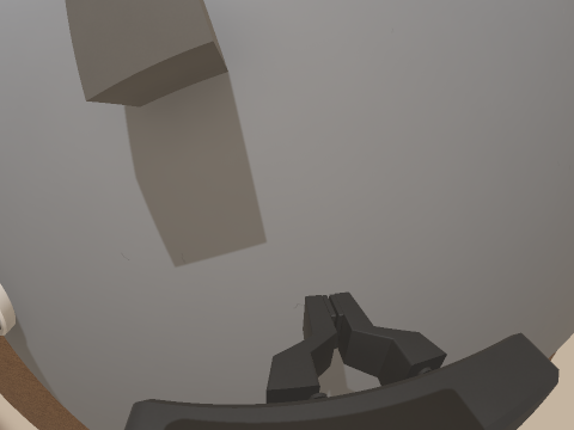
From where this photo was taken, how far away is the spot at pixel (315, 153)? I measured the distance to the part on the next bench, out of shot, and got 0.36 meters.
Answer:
The camera depth at the spot at pixel (315, 153) is 0.133 meters.
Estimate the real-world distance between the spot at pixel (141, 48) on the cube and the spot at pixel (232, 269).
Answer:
A straight line from the spot at pixel (141, 48) on the cube to the spot at pixel (232, 269) would be 0.123 meters long.
